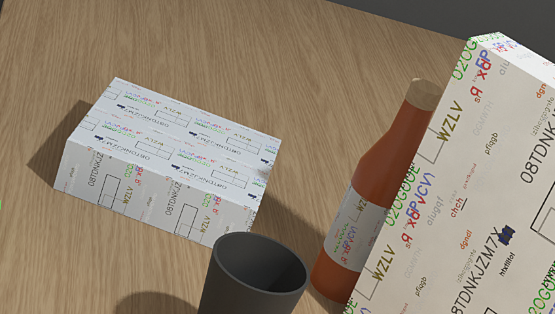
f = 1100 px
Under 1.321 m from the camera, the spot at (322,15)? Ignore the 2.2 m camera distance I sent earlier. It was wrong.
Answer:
no
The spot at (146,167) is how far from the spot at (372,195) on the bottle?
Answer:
Estimated: 0.218 m.
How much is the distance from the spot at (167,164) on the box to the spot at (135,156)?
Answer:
Around 0.032 m, point to point.
